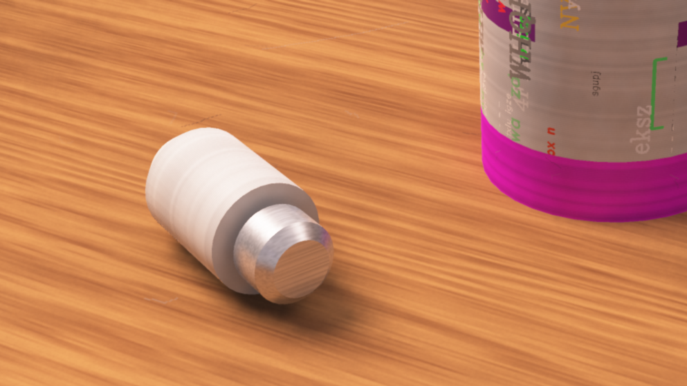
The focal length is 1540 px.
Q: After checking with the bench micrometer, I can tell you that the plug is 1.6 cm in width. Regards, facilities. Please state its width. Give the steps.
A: Actual size = 1.6 cm (given)
So the width is 1.6 cm.
